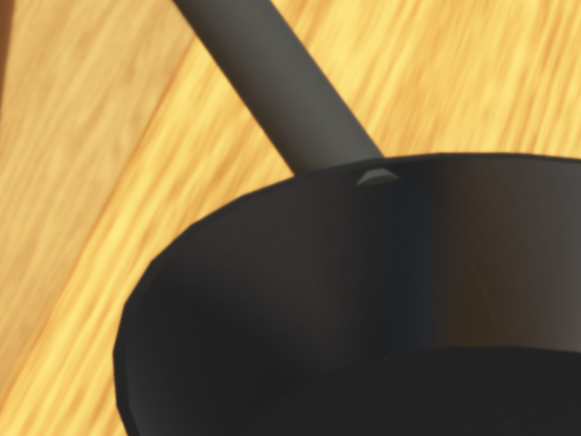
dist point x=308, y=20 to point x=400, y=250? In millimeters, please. 172 millimeters
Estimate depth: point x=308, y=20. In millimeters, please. 1016 millimeters
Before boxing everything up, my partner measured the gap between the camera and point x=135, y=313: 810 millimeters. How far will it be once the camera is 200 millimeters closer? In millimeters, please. 610 millimeters
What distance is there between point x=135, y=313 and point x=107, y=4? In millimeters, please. 2277 millimeters
